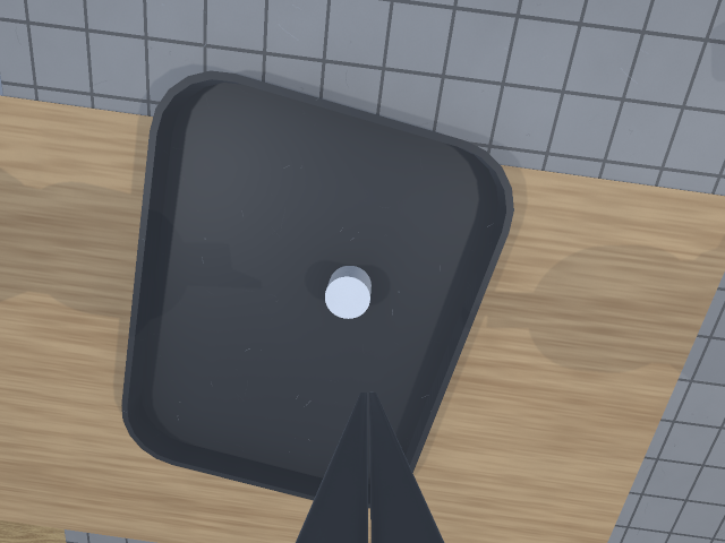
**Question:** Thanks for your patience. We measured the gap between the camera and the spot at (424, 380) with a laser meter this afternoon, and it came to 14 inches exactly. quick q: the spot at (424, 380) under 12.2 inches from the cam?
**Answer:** no

